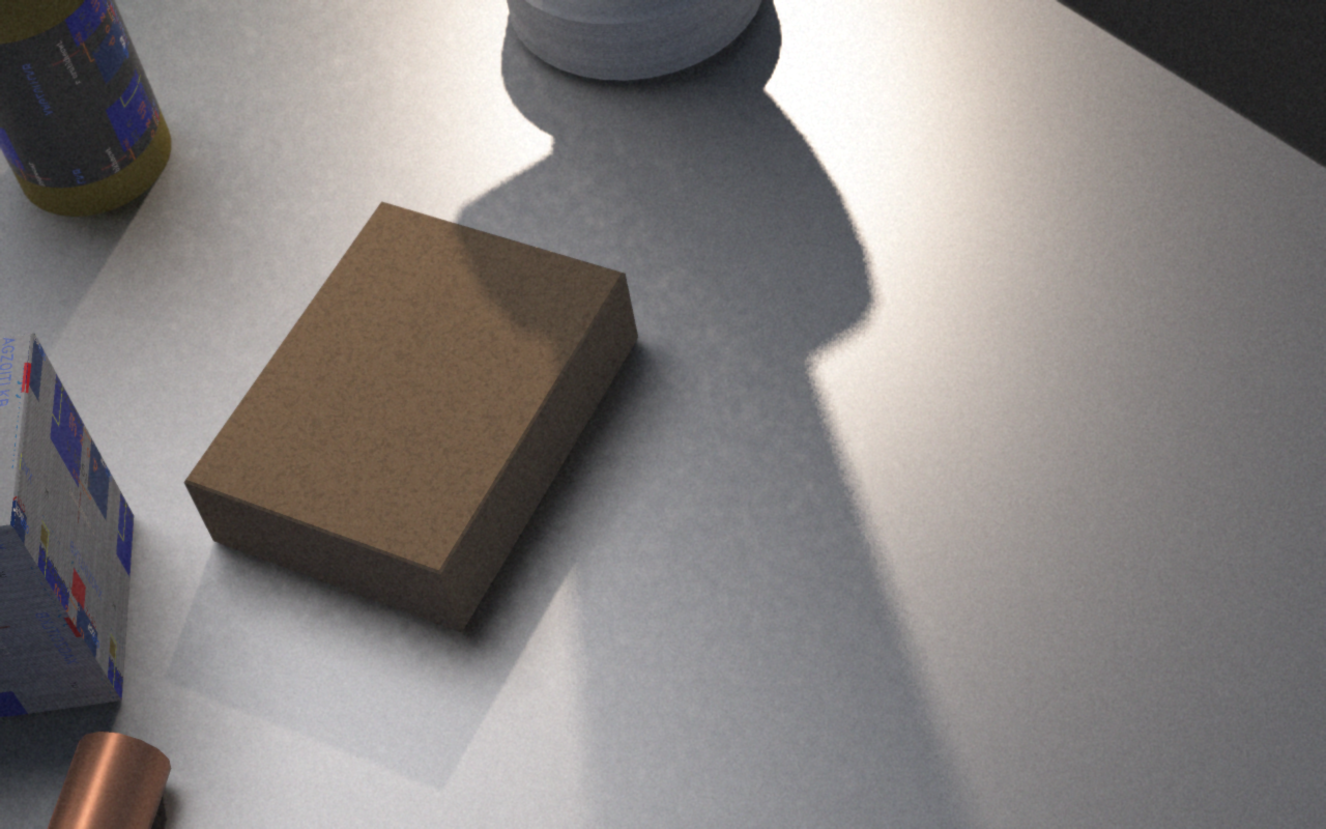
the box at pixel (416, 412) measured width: 9.5 cm.
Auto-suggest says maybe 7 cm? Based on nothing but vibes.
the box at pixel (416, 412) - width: 9.5 cm.
